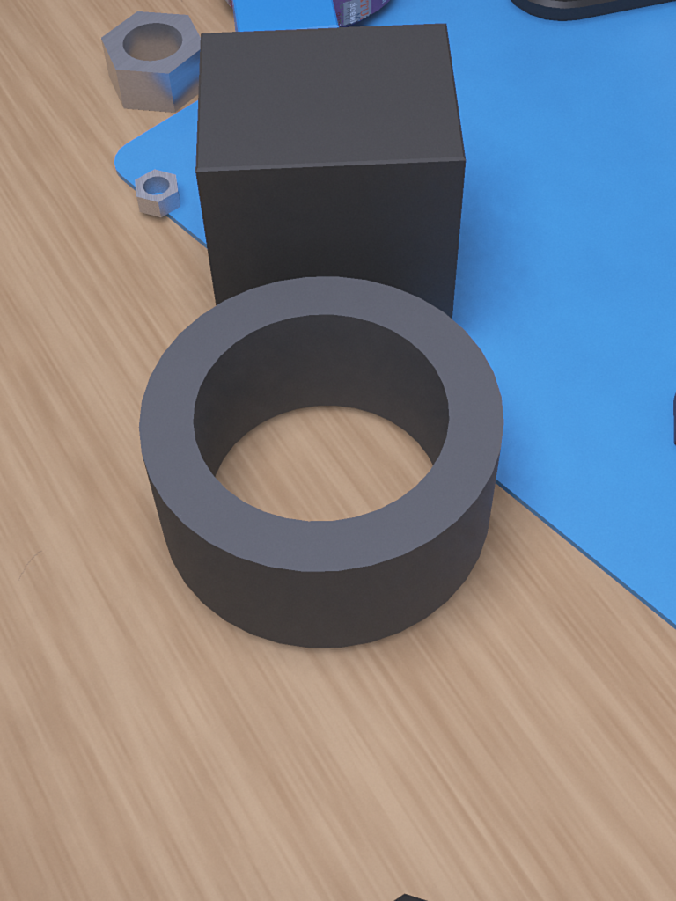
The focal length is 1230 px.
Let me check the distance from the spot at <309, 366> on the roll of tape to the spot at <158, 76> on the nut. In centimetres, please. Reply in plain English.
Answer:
About 17 cm, straight-line.
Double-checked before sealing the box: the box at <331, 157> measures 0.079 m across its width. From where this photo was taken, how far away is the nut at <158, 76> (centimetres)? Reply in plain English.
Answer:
The depth is 49 cm.
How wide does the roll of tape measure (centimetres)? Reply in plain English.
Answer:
10.1 cm
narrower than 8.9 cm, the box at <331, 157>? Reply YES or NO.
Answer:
YES.
